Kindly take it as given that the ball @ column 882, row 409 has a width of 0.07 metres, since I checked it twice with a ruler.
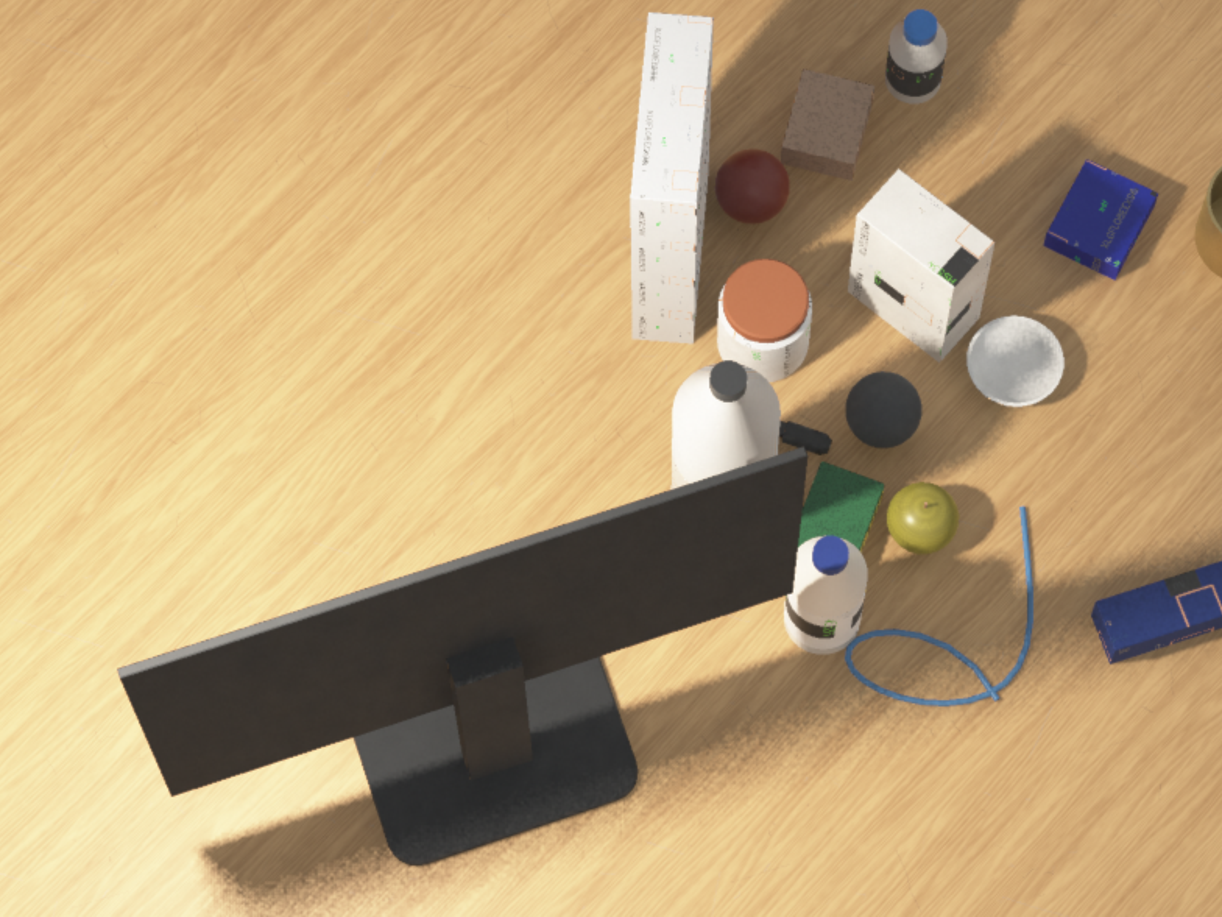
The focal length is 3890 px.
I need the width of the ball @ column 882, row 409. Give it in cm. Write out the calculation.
Real size ≈ 7.0 cm (your figure)
Answer: 7.0 cm
